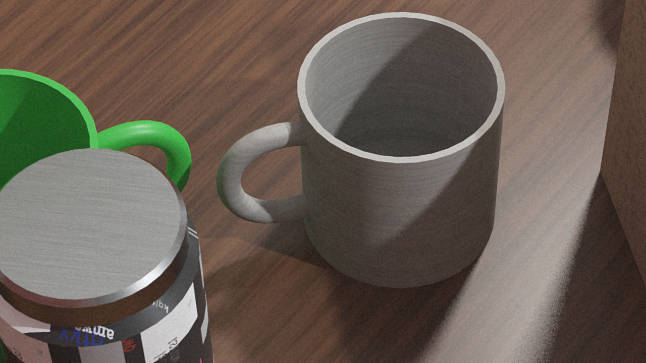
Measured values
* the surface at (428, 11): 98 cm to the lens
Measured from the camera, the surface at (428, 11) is 98 cm away.
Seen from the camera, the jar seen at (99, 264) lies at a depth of 68.6 cm.
